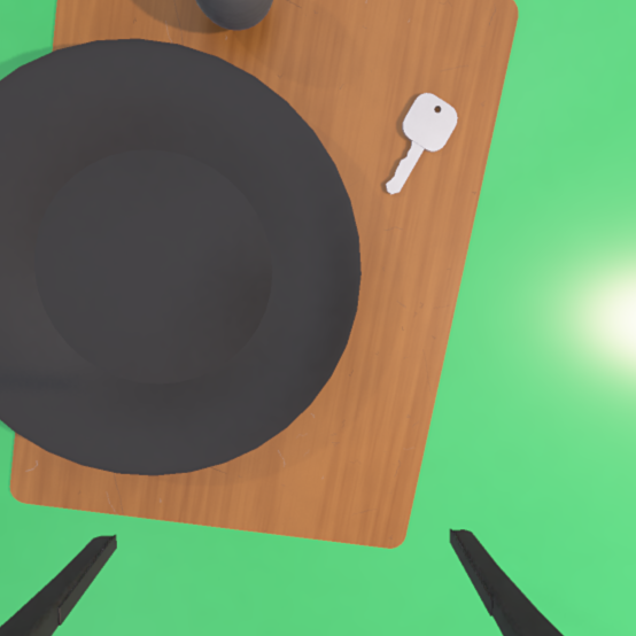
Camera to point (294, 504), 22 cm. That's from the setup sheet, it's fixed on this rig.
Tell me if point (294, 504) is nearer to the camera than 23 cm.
Yes
